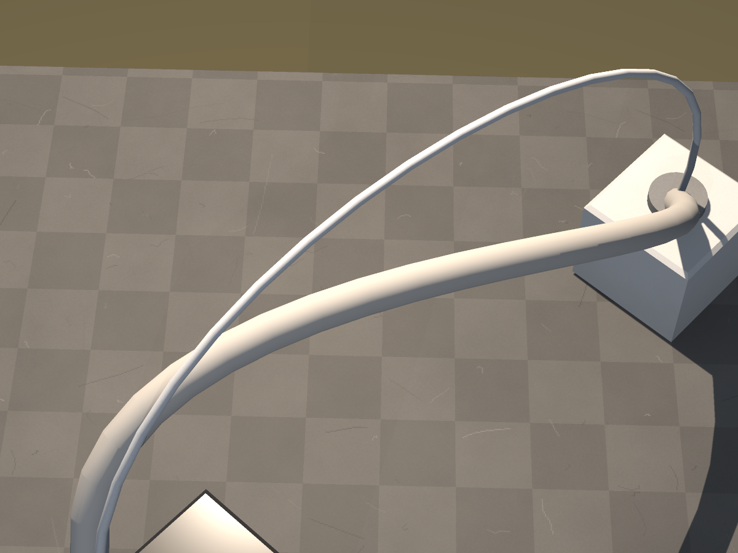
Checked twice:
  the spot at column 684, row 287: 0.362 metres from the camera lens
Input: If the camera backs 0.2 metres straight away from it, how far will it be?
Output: 0.562 metres
